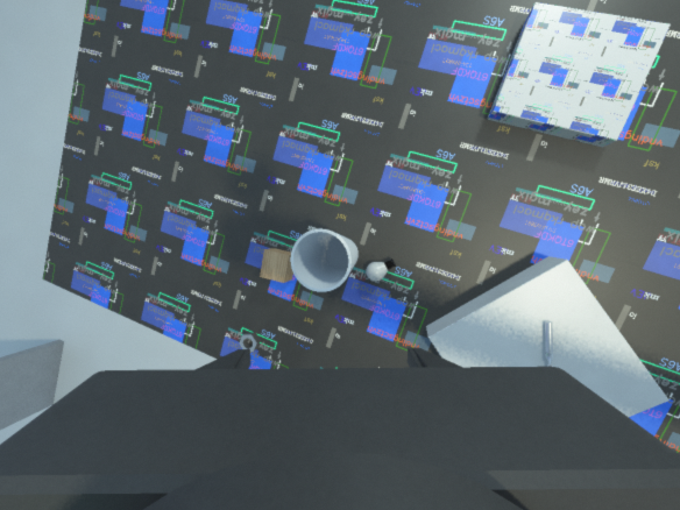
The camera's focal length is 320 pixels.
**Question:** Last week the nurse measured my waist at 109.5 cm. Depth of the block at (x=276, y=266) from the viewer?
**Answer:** ~42.7 cm

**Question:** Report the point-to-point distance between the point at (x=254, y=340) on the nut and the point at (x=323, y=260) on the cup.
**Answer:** ~16.4 cm

